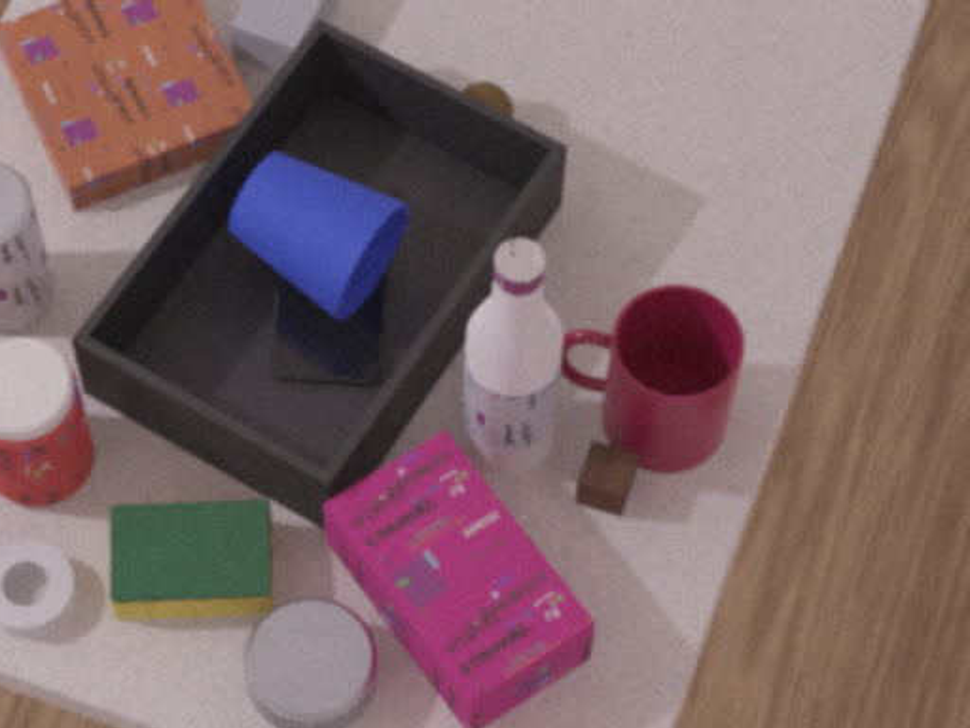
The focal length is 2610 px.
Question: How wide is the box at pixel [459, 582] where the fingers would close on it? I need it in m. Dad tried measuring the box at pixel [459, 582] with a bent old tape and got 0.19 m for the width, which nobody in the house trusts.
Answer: 0.1

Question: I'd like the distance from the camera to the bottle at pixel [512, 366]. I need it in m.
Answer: 1.61

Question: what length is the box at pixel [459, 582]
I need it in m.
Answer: 0.17

